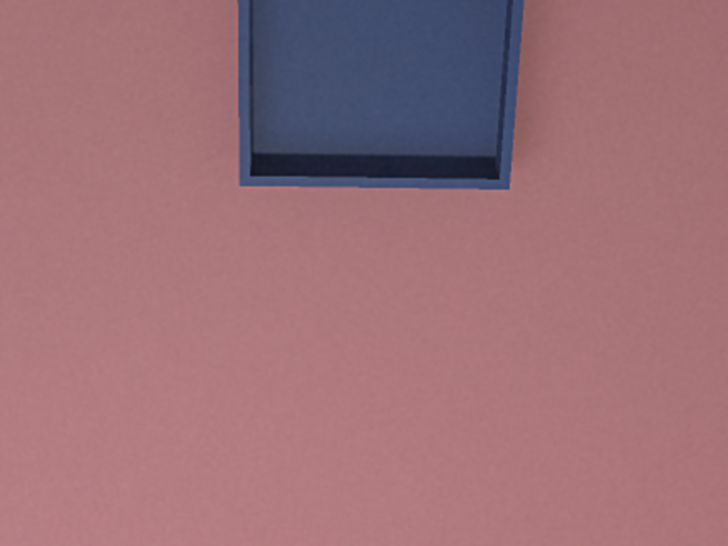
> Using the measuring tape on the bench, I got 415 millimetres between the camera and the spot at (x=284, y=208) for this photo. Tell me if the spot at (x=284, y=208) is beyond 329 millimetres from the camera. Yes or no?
Yes
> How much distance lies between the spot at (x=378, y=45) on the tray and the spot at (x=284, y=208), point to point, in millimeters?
59
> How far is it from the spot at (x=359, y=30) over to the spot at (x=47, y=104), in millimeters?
96
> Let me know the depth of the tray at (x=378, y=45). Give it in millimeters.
394
